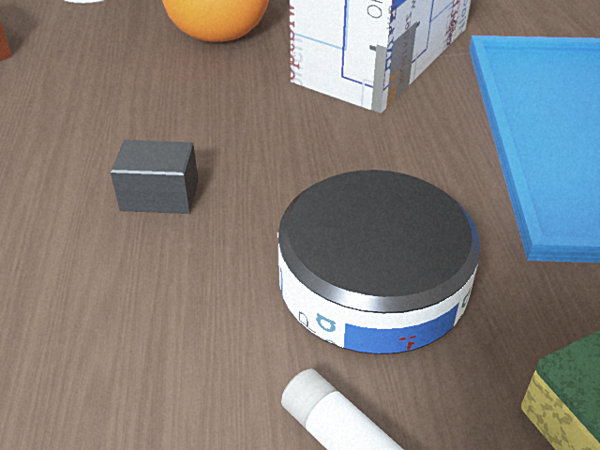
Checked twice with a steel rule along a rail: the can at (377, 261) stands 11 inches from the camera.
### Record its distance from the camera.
11 inches.

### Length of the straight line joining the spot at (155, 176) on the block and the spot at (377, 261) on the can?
About 4.9 inches.

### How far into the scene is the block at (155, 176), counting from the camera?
About 13.3 inches.

